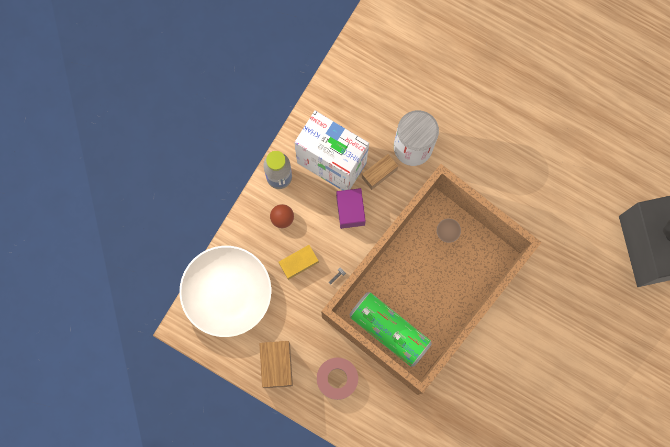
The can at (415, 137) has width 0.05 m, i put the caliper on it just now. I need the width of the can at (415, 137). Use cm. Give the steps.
True size = 5.0 cm (your figure)
So the width is 5.0 cm.
